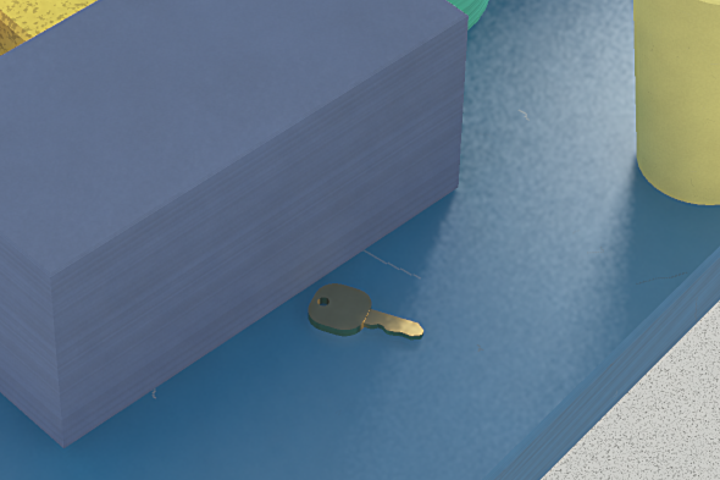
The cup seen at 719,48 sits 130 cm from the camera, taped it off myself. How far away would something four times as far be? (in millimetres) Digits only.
5200
